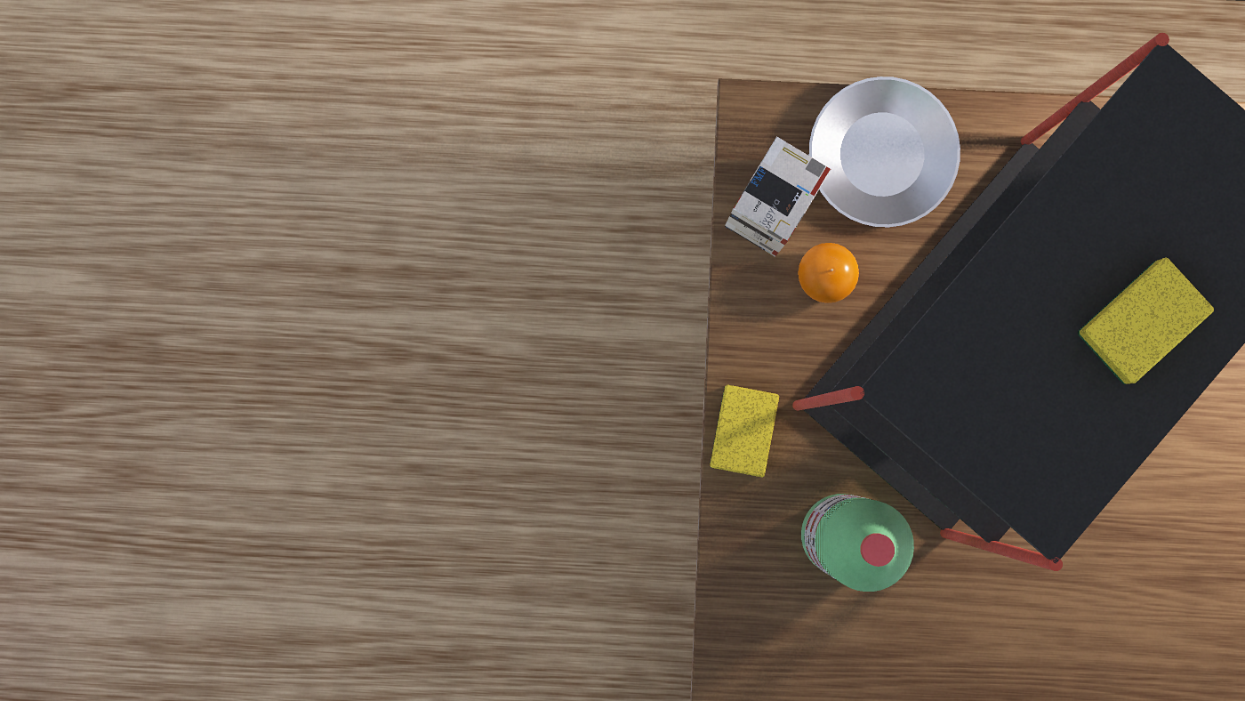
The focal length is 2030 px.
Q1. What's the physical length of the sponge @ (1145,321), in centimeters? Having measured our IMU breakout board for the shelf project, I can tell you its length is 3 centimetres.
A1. My estimate is 9 centimetres.

